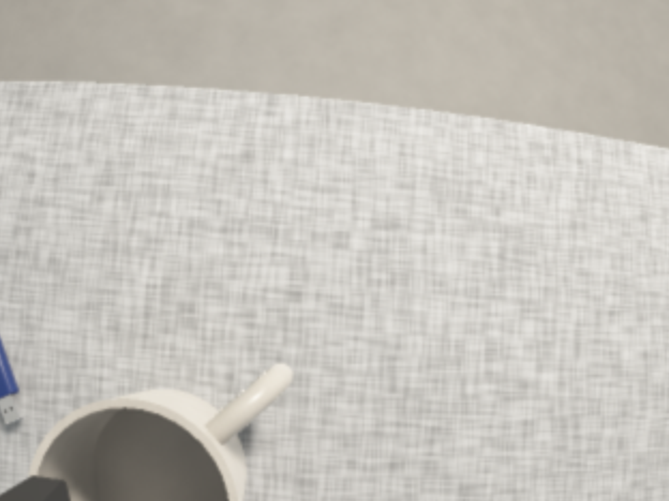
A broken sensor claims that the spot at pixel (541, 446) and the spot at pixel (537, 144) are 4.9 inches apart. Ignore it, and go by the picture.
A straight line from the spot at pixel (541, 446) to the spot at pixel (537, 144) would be 6.2 inches long.
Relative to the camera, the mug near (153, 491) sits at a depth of 10.6 inches.
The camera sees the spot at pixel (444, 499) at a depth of 11.2 inches.
